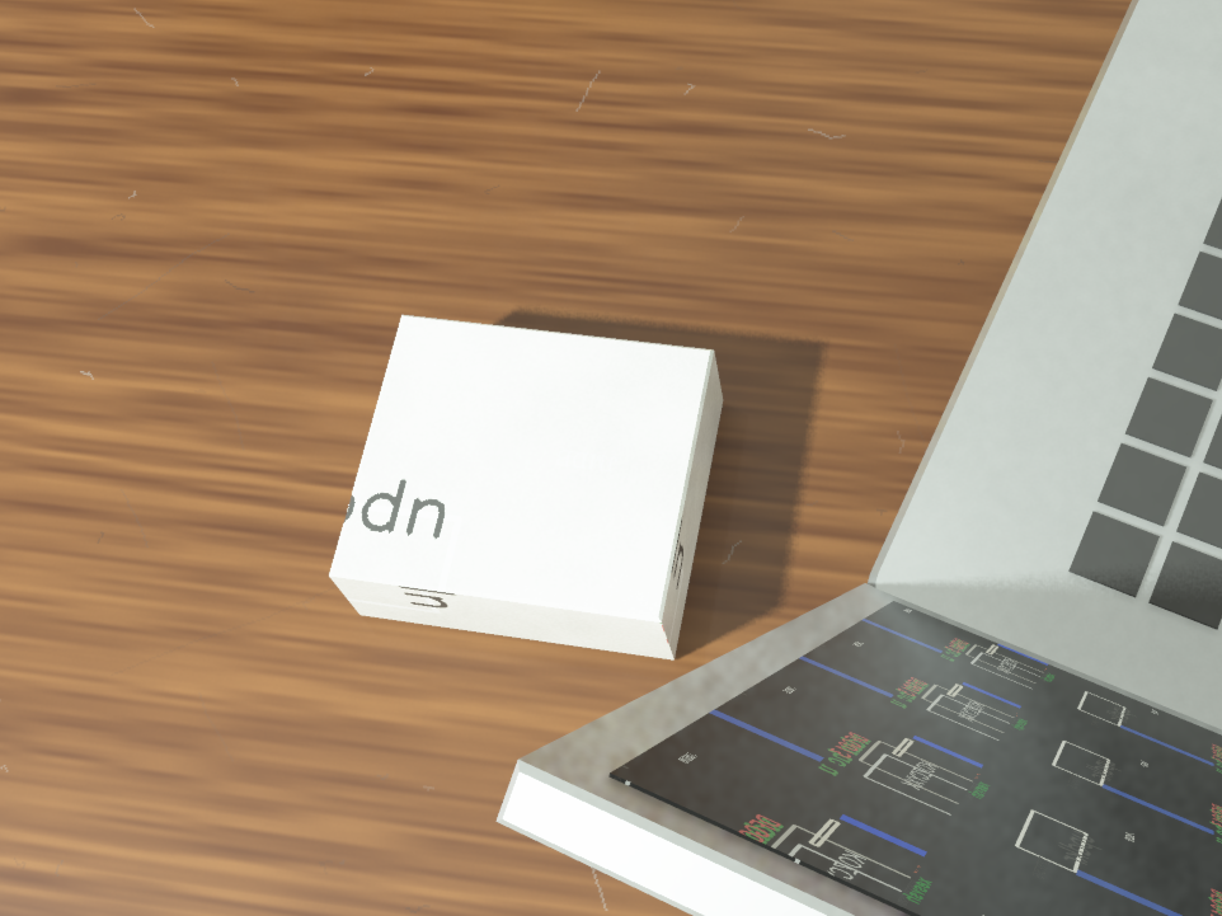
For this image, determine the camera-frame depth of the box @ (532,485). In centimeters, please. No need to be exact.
41 cm, roughly.
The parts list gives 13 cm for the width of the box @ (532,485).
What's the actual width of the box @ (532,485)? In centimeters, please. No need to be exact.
The stated value is 13 cm.
